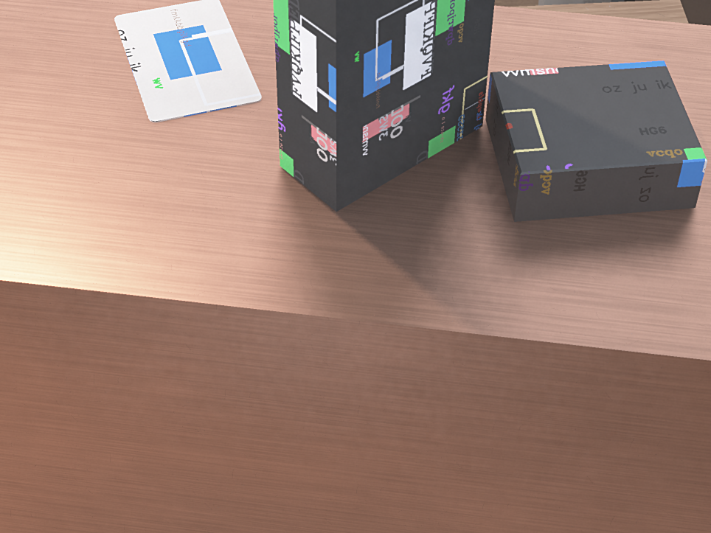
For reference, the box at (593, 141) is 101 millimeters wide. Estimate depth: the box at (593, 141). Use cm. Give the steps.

Physical span ≈ 10.1 cm (your figure)
Endpoints: (493, 147), (694, 132)
Span in pixels = sqrt((694 - 493)^2 + (147 - 132)^2) = 202 px
Focal length ≈ 1400 px
Depth = focal length * physical span / span in pixels = 1400 * 10.1 / 202 = 70.0 cm
